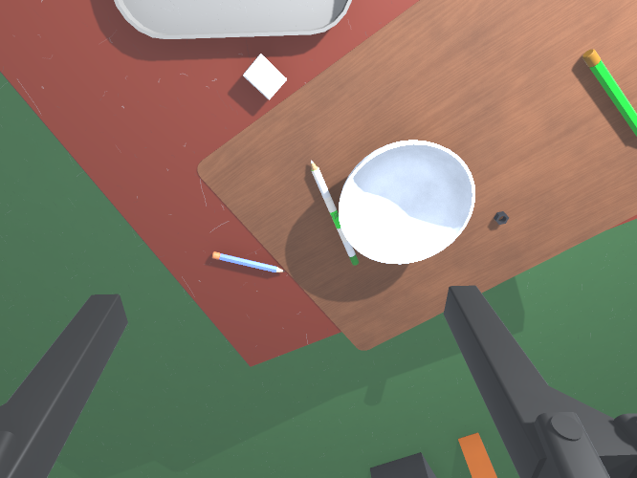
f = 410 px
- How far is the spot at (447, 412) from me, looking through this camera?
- Maybe 175.2 centimeters.
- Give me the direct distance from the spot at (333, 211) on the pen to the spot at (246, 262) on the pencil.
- I get 11.9 centimeters.
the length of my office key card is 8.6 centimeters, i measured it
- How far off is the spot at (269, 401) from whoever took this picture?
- 165.2 centimeters or so.
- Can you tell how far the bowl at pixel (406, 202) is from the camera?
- Looks like 45 centimeters.
